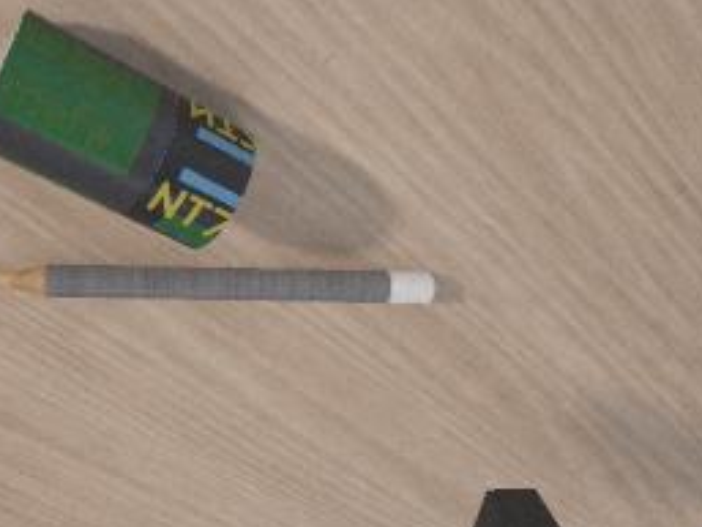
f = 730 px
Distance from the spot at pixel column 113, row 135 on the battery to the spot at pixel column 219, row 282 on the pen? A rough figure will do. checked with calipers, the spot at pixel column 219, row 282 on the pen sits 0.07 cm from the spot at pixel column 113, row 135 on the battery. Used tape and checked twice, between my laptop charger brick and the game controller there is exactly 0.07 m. I think there's been a mix-up: it looks like 0.07 m, not 0.07 cm.
